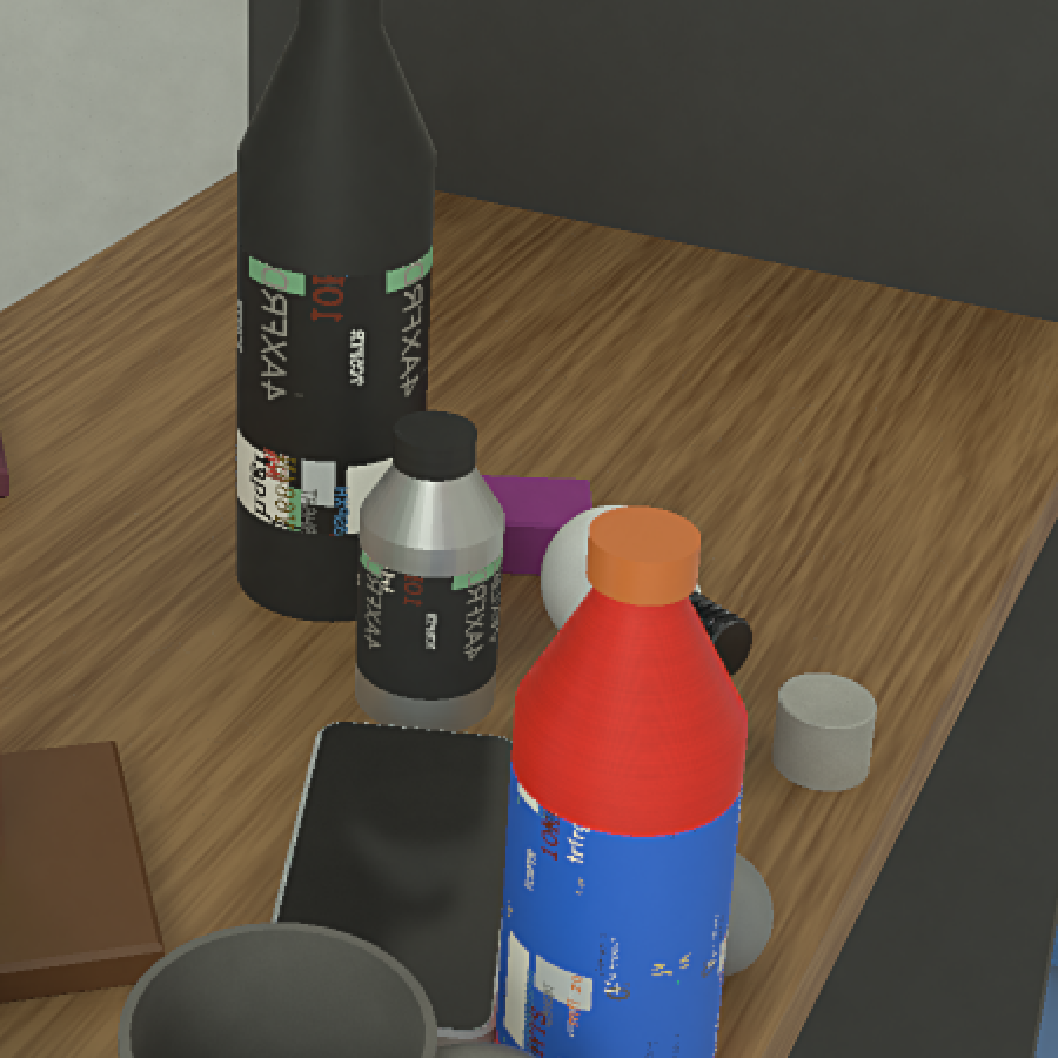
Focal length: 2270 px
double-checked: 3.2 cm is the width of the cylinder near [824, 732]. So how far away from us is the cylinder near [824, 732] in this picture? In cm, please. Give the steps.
True size ≈ 3.2 cm, as given
Endpoints: (776, 726), (870, 738)
Apparent size = √((870 − 776)² + (738 − 726)²) = 95 px
Distance from the camera = focal length × true size / apparent size = 2270 × 3.2 / 95 = 76.5 cm
